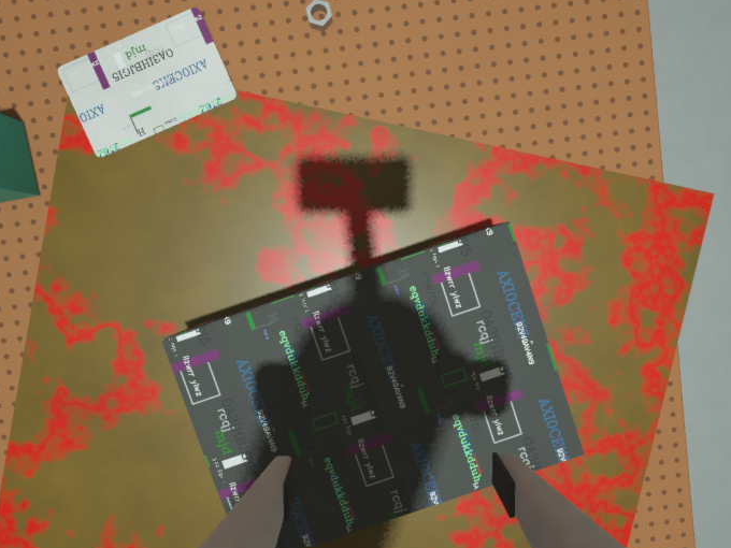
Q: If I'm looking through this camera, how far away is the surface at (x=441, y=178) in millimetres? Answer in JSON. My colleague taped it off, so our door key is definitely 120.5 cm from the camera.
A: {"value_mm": 255}
